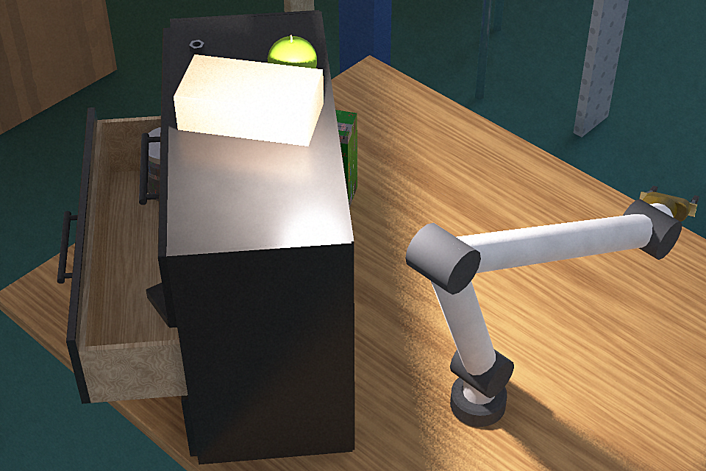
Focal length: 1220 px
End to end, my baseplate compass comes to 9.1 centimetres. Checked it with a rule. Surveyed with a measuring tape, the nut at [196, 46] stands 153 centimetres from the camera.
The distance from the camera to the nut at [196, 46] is 153 centimetres.
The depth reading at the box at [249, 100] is 138 centimetres.
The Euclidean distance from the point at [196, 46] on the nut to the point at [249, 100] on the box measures 19 centimetres.
